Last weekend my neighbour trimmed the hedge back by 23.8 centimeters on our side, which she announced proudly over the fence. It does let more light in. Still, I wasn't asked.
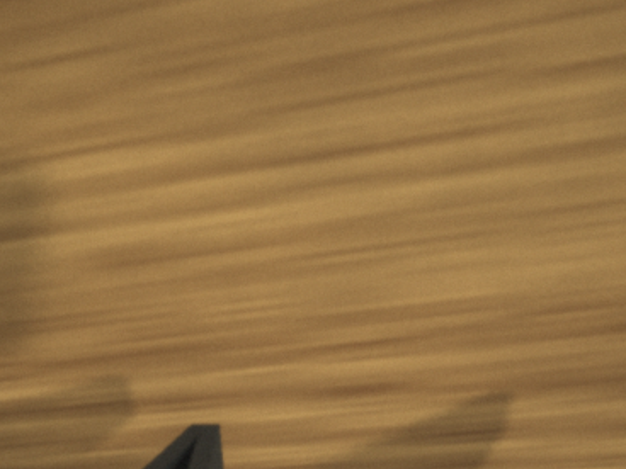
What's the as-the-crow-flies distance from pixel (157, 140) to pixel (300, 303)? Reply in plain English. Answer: The vector from pixel (157, 140) to pixel (300, 303) has a length of 4.6 centimeters.
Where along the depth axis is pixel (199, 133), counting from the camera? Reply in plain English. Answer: Pixel (199, 133) has a depth from the camera of 10.3 centimeters.
